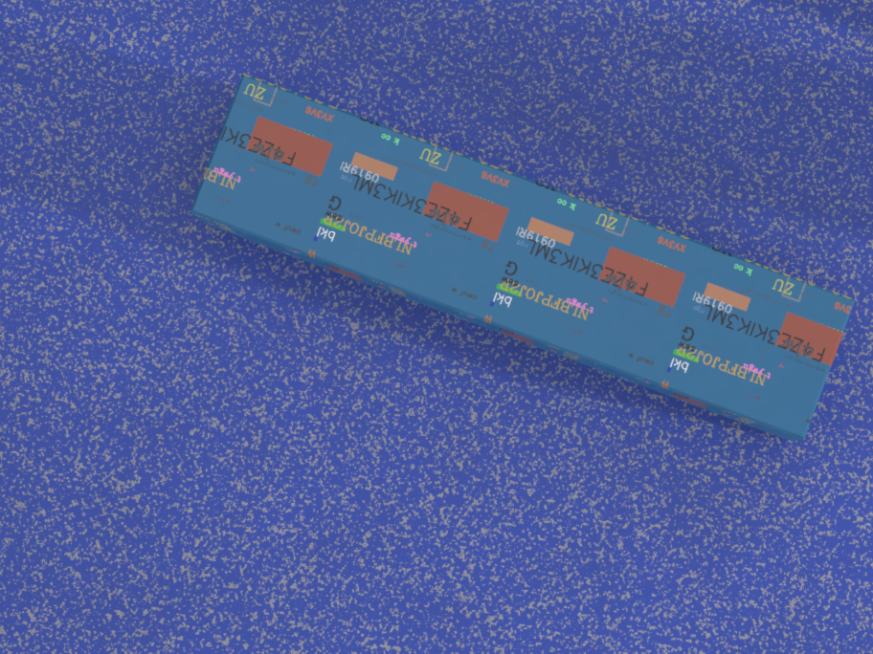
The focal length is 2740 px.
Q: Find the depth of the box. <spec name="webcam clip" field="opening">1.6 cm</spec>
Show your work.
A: Physical span ≈ 4.6 cm
Edge pixels: (495, 330), (548, 186)
Span in the image = √((548 − 495)² + (330 − 186)²) = 153 px
Depth = focal length × physical span / span in the image = 2740 × 4.6 / 153 = 82.4 cm
